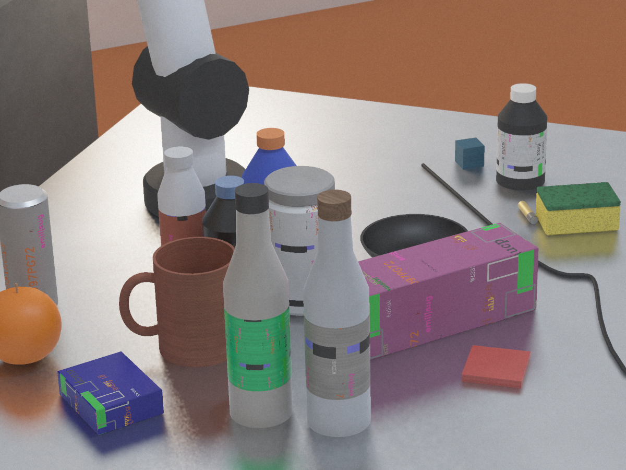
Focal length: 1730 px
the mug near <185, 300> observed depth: 1.7 m.
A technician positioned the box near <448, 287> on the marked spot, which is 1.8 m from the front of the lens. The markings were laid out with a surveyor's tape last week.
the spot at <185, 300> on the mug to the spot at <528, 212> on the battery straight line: 0.5 m.
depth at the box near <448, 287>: 1.8 m.
